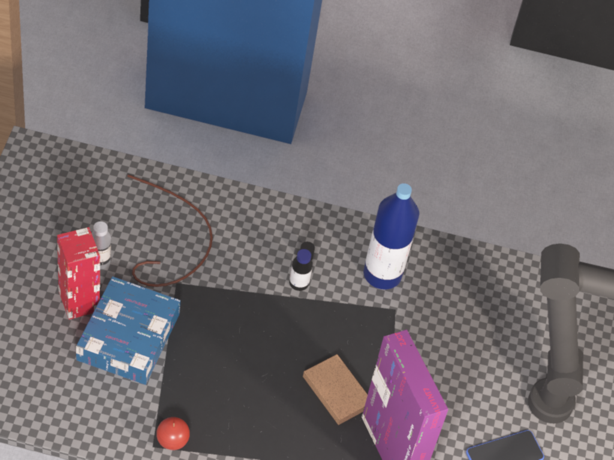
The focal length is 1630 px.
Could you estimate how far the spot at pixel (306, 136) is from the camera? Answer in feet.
16.3
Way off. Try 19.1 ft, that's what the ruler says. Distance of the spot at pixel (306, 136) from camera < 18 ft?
No.
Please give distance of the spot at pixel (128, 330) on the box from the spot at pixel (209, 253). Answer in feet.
1.2
